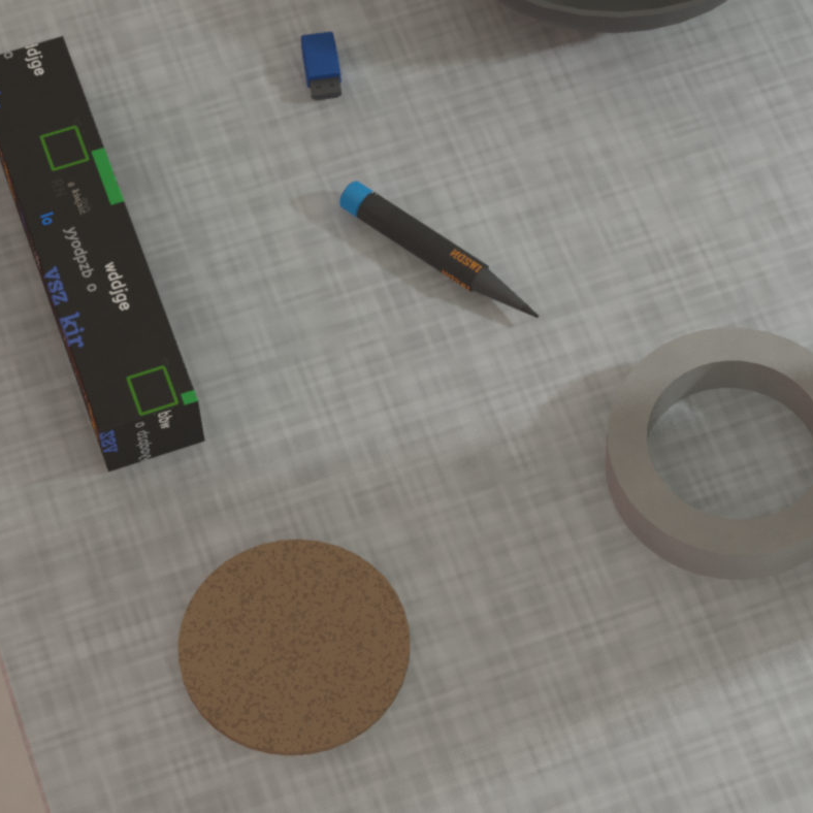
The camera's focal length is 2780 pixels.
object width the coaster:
3.7 inches
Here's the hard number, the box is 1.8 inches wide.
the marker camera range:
49.5 inches
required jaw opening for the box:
1.8 inches
